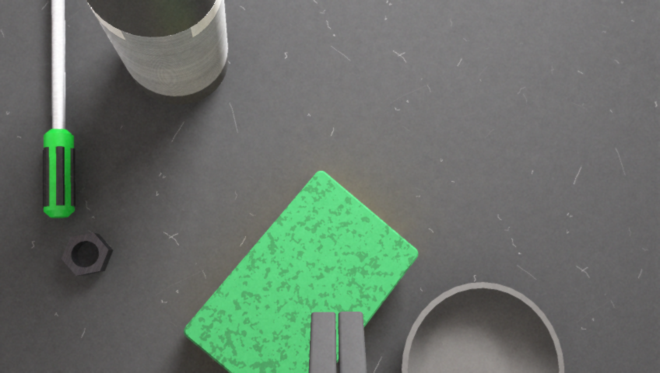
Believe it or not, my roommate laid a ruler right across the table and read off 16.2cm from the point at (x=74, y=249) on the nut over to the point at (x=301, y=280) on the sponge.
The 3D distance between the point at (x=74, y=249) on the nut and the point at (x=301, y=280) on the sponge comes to 16.2cm.
